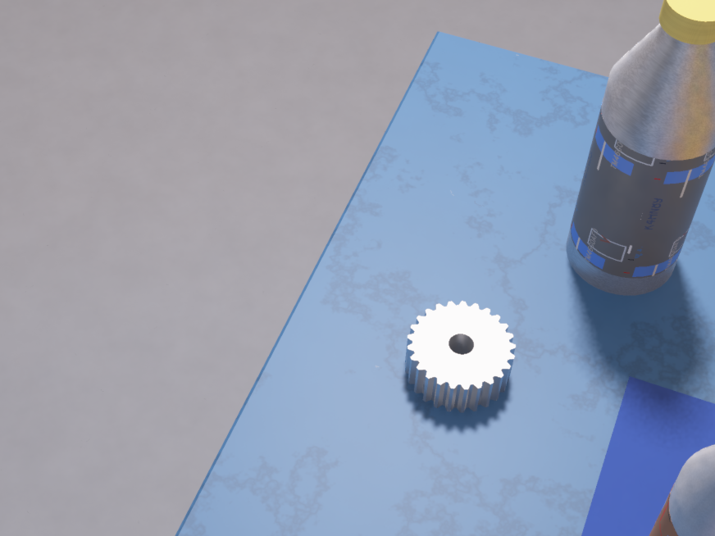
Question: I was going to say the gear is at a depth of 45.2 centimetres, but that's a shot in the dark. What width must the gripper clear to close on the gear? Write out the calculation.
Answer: Depth ≈ 60.8 cm
Edges: (406, 351), (513, 362)
Apparent size = √((513 − 406)² + (362 − 351)²) = 108 px
Focal length ≈ 1230 px
Real size = depth × apparent size ÷ focal length = 60.8 × 108 ÷ 1230 = 5.3 cm
